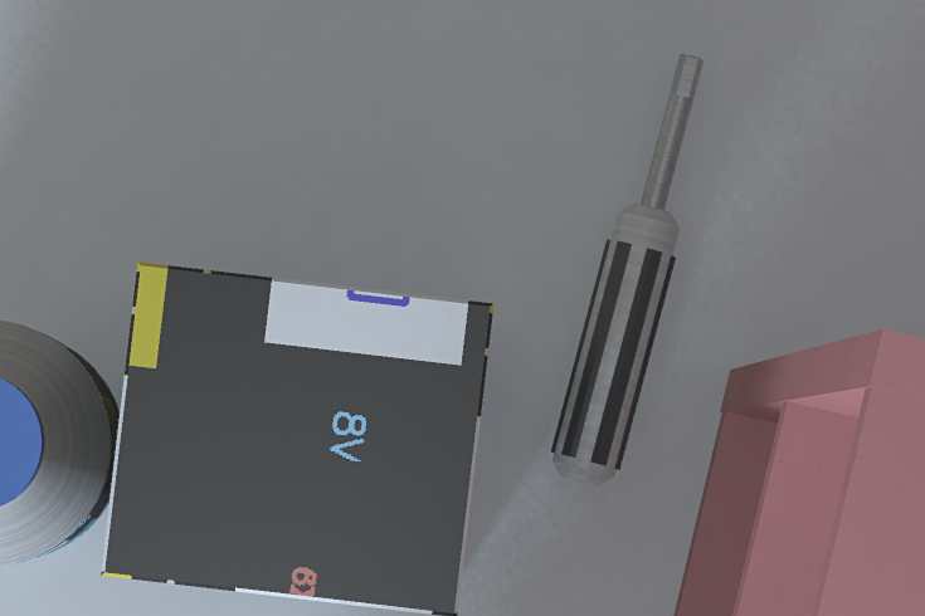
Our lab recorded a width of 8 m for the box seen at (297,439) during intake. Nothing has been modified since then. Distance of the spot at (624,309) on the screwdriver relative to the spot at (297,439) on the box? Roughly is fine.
13cm or so.
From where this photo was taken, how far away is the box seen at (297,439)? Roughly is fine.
Its depth is about 107cm.
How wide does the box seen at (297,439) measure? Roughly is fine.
I think there's been a mix-up: it looks like 8cm, not 8 m.
